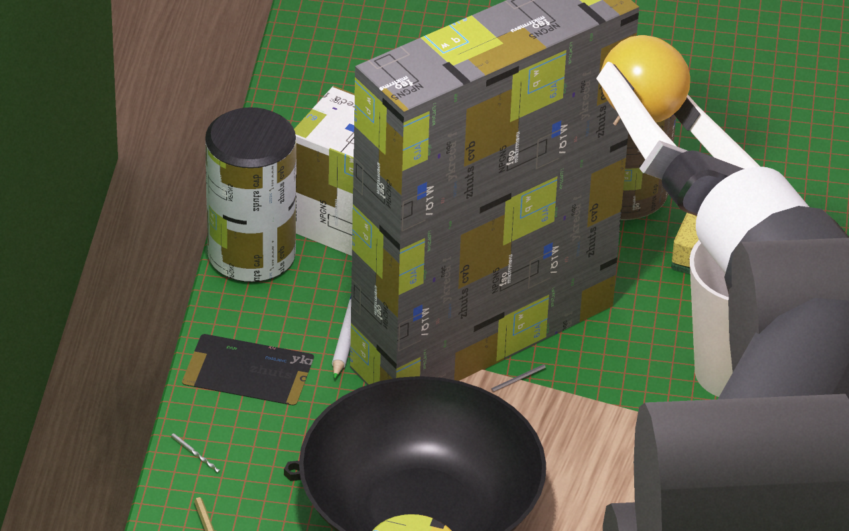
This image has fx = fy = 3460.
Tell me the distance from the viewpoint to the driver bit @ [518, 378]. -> About 251 cm.
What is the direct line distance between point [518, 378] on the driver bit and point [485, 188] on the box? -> About 18 cm.
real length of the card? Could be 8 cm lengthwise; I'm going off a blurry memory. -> About 9 cm.
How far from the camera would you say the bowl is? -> About 245 cm.
